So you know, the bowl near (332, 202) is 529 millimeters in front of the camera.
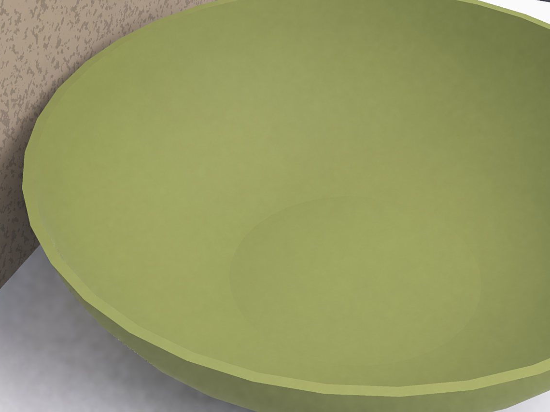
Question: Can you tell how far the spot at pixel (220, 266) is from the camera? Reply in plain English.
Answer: Relative to the camera, the spot at pixel (220, 266) sits at a depth of 495 millimeters.

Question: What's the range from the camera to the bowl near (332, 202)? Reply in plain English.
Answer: Measured from the camera, the bowl near (332, 202) is 529 millimeters away.

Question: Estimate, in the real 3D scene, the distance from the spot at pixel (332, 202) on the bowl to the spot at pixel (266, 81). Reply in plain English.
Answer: In the real scene, the spot at pixel (332, 202) on the bowl and the spot at pixel (266, 81) are separated by 66 millimeters, point to point.

